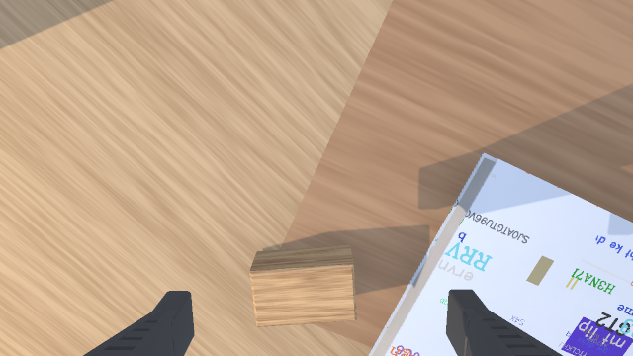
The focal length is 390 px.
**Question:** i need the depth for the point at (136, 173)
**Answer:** about 207 mm

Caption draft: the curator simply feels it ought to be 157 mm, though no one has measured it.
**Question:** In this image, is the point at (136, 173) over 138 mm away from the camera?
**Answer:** yes

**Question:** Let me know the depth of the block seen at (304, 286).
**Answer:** about 192 mm

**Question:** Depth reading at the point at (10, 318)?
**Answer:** about 228 mm

